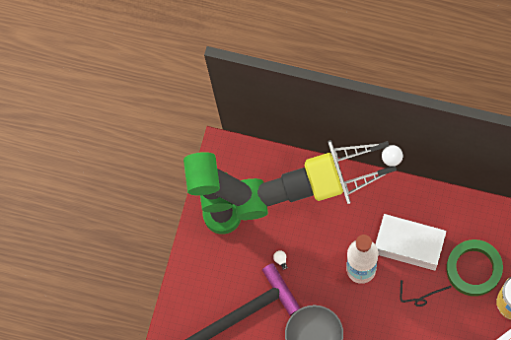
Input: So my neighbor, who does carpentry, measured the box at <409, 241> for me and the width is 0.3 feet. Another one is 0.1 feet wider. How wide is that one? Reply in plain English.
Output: That comes to 0.4 feet.
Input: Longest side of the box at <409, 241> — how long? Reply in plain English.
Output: The overall length of the box at <409, 241> works out to 0.5 feet.
